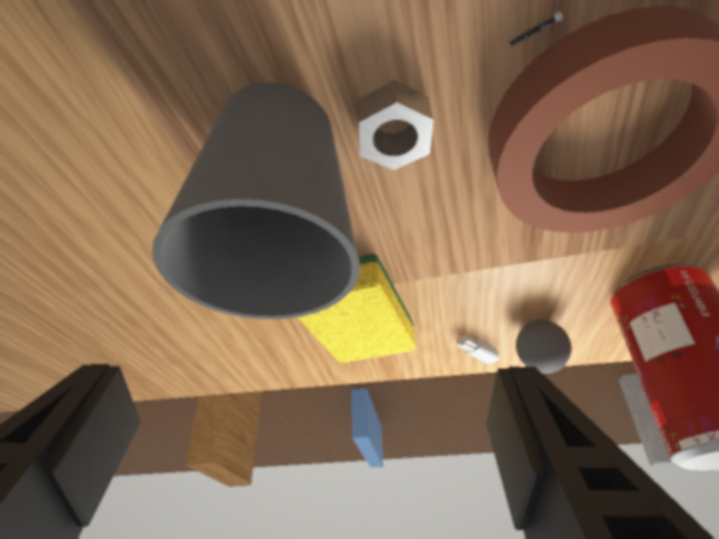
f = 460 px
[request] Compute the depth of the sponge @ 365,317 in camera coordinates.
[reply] roughly 32.1 centimeters
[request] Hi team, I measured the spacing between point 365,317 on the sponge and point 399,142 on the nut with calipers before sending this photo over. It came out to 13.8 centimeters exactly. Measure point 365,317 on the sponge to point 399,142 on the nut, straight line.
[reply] 13.8 centimeters
